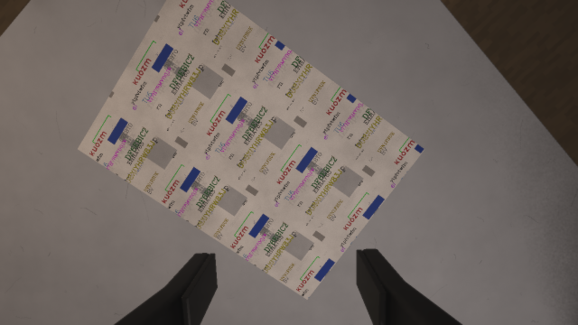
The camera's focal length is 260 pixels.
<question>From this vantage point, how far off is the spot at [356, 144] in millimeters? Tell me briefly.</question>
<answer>Depth: 273 millimeters.</answer>
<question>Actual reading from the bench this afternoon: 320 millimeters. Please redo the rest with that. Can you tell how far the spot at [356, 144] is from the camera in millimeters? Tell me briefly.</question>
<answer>Based on your figure, 320 millimeters.</answer>
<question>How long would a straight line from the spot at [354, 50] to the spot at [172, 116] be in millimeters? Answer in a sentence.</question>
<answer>I get 230 millimeters.</answer>
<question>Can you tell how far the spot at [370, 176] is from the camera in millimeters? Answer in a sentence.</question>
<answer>It's 325 millimeters away.</answer>
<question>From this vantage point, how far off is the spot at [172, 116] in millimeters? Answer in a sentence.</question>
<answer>The camera is 316 millimeters from the spot at [172, 116].</answer>
